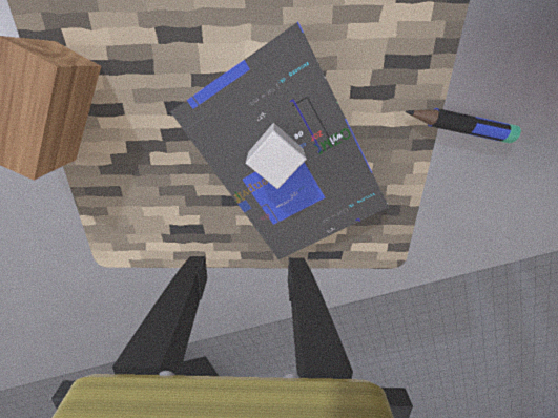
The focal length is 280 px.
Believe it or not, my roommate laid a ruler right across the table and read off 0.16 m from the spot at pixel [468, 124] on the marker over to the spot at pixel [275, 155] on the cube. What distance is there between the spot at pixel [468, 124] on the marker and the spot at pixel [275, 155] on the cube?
The 3D distance between the spot at pixel [468, 124] on the marker and the spot at pixel [275, 155] on the cube comes to 0.16 m.
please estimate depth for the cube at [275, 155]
The cube at [275, 155] sits 0.207 m from the camera.
